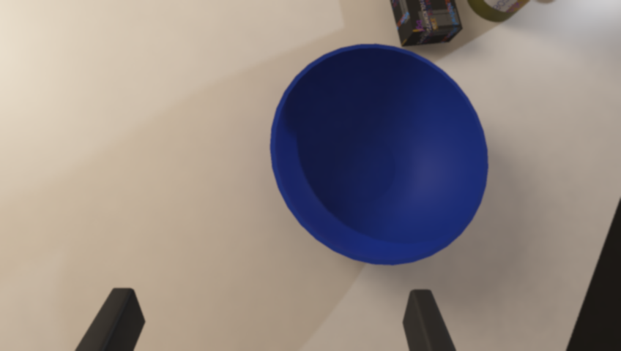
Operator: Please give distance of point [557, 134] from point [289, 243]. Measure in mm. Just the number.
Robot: 248
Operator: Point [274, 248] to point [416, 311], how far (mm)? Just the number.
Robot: 155
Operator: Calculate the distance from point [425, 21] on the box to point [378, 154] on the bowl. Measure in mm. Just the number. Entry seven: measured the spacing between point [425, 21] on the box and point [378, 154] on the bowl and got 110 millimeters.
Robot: 110
